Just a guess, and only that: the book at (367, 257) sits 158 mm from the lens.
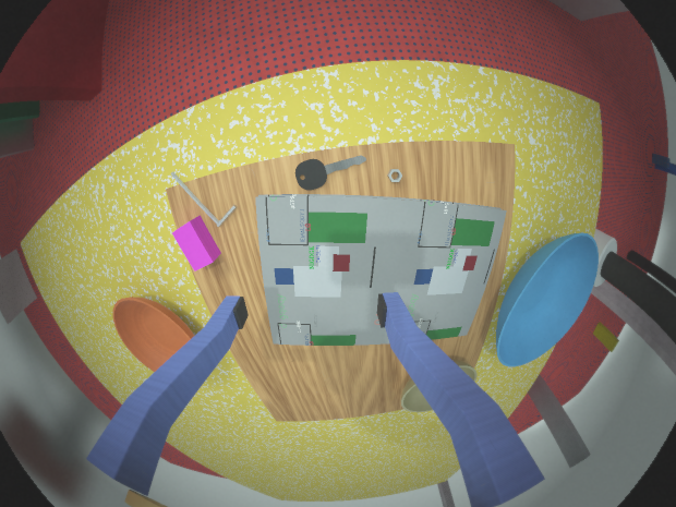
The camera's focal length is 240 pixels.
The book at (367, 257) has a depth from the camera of 190 mm.
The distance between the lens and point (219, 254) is 188 mm.
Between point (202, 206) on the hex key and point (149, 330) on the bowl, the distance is 198 mm.
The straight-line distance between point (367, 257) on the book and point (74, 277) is 422 mm.
